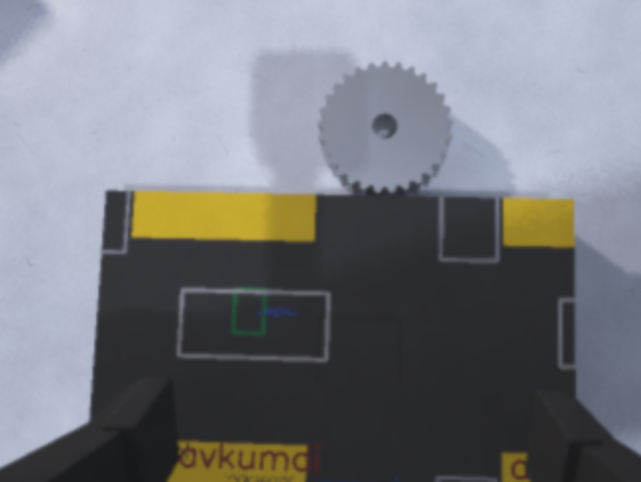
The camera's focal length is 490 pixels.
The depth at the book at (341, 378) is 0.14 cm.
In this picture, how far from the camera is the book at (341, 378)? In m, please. I think there's been a mix-up: it looks like 0.139 m, not 0.14 cm.
